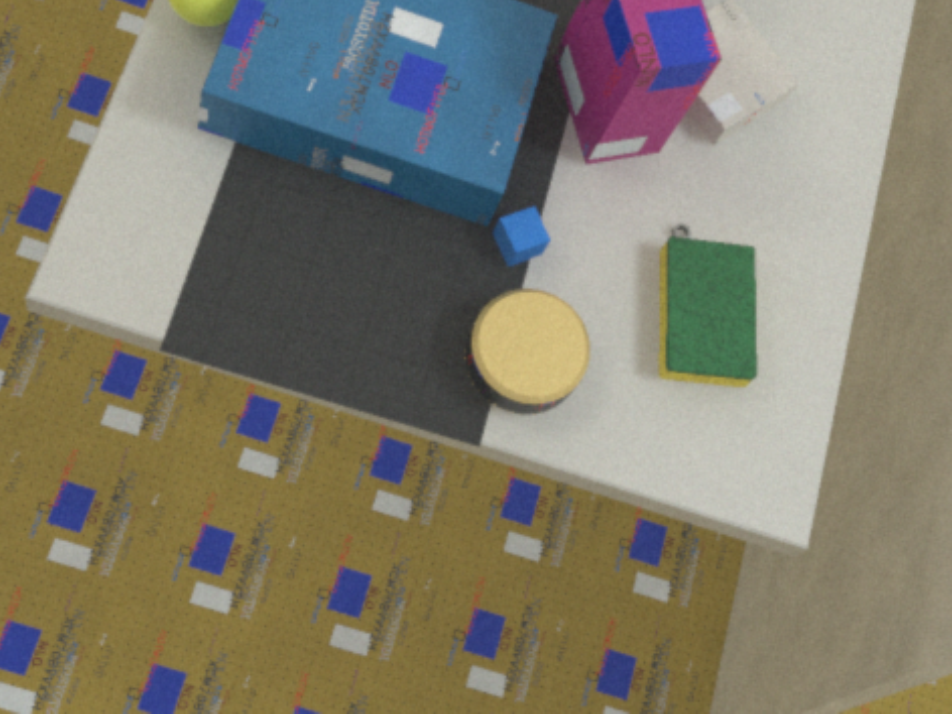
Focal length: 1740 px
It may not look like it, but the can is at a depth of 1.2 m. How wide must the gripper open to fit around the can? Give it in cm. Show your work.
Depth ≈ 120.0 cm (as stated)
Edge pixels: (474, 325), (580, 378)
Size in the image = √((580 - 474)² + (378 - 325)²) = 119 px
Real size = depth · size in the image / focal length = 120.0 · 119 / 1740 = 8.2 cm
